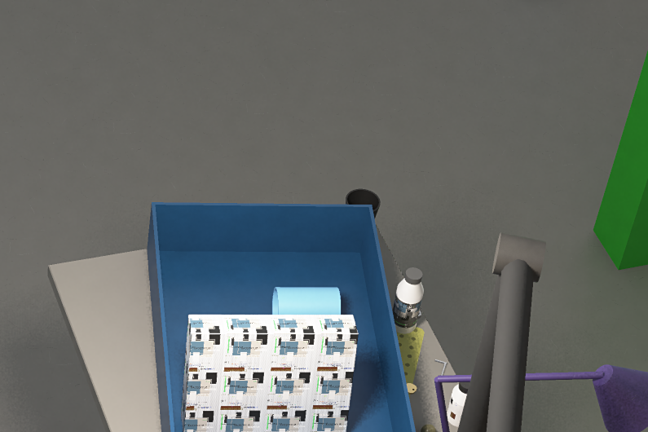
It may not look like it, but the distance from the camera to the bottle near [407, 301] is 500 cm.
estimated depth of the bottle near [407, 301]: 500 cm
